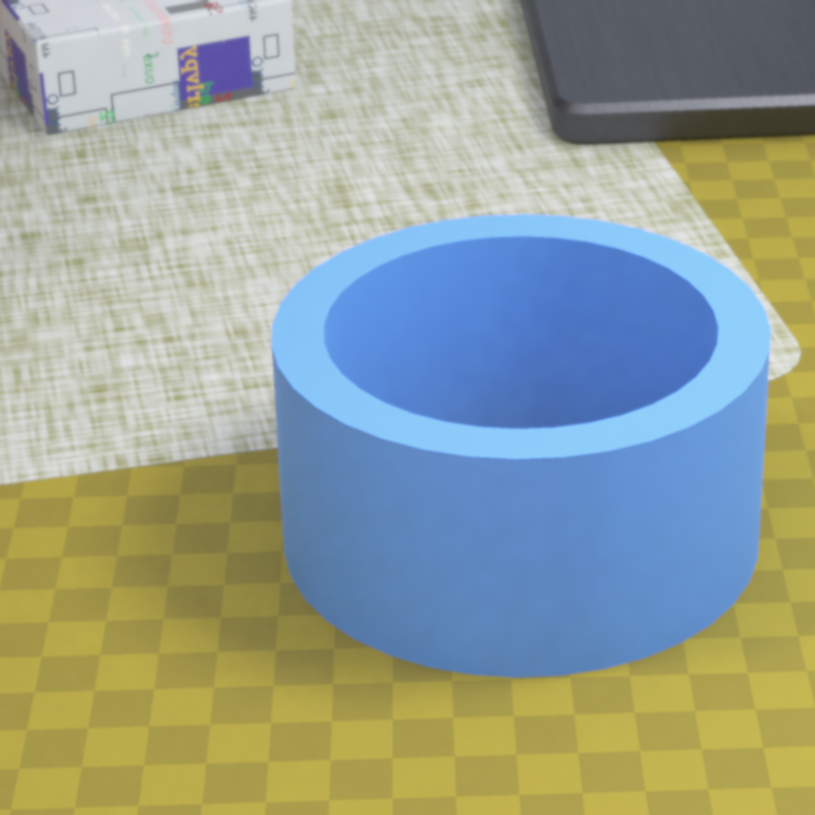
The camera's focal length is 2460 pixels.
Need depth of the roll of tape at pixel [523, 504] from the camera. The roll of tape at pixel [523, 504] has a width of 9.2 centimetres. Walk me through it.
Physical size ≈ 9.2 cm (as stated)
Edge pixels: (278, 446), (763, 446)
Apparent size = 763 - 278 = 485 px
Depth = focal length × physical size / apparent size = 2460 × 9.2 / 485 = 46.7 cm
